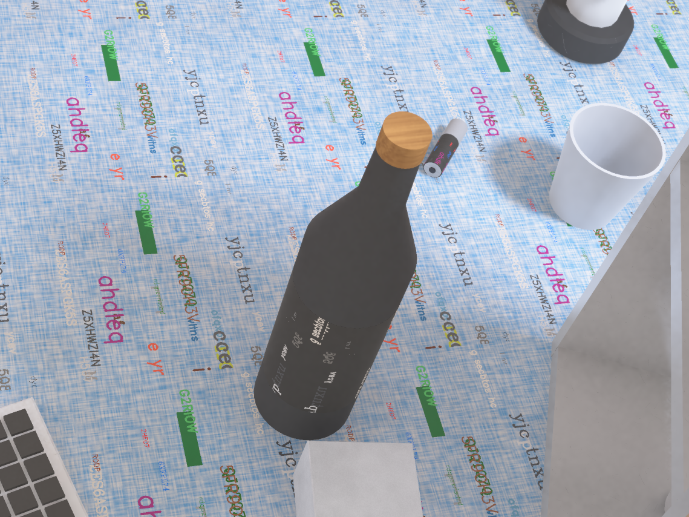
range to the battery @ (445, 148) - 116 centimeters
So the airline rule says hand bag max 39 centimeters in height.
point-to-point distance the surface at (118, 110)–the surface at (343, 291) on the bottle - 39 centimeters
